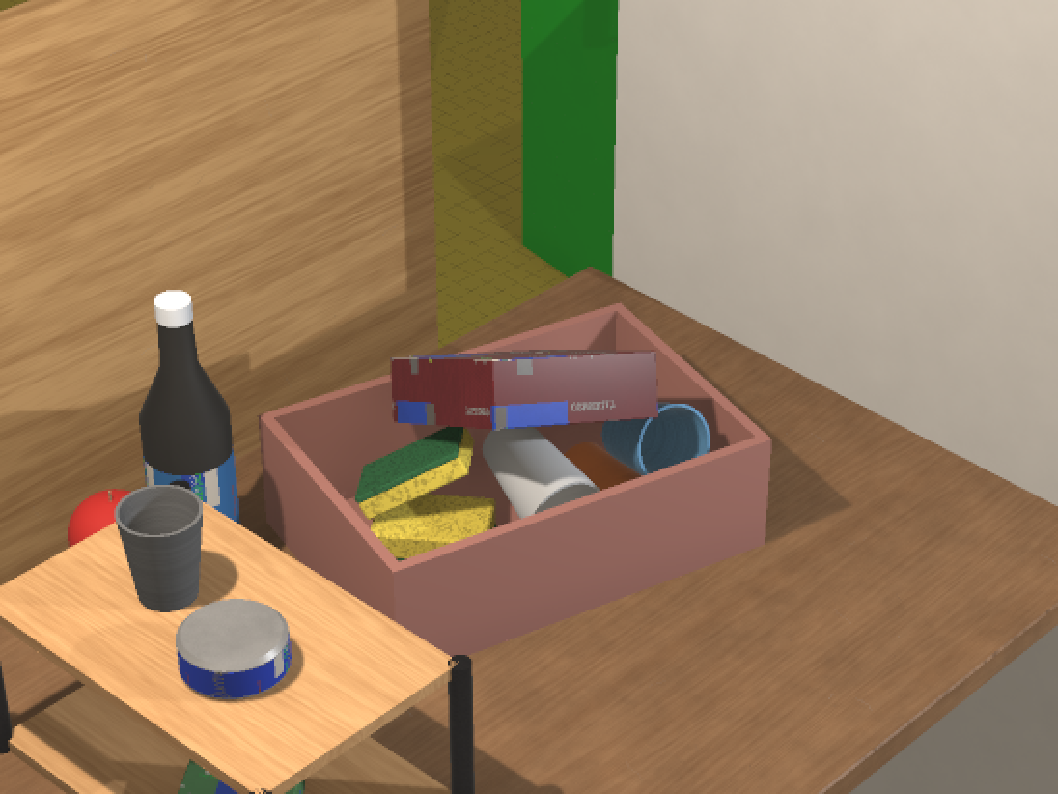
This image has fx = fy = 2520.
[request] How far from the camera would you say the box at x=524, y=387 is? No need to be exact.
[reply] ~215cm.
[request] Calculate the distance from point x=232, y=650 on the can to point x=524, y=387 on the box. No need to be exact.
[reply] ~39cm.
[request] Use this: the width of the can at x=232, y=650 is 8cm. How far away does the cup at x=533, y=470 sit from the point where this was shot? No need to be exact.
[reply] ~213cm.
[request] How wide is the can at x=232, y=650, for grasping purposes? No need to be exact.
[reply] 8cm.
